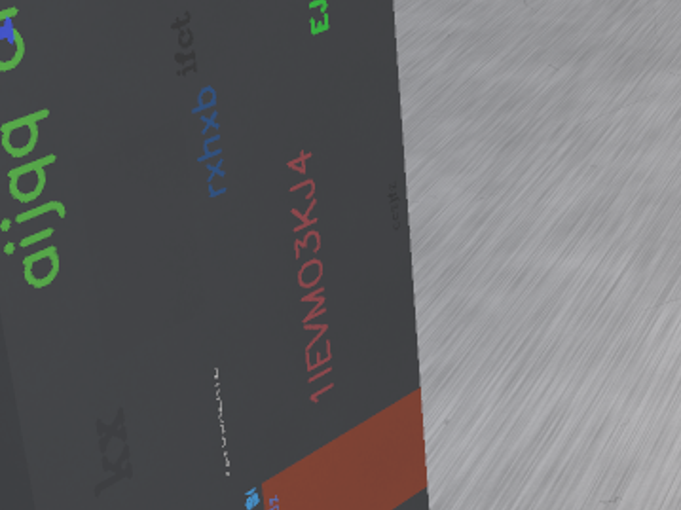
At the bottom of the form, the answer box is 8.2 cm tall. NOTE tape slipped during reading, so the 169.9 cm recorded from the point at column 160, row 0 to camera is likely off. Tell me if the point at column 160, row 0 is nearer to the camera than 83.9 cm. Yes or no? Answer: Yes
